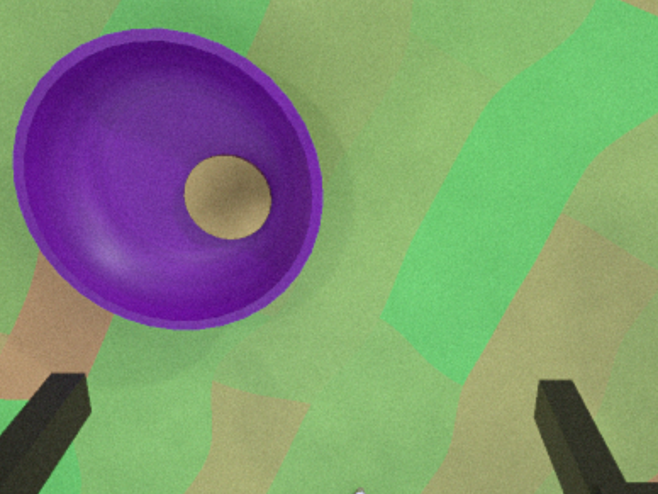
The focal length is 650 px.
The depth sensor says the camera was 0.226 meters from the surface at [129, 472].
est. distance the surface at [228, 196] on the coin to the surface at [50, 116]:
0.048 meters.
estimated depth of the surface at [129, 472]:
0.226 meters.
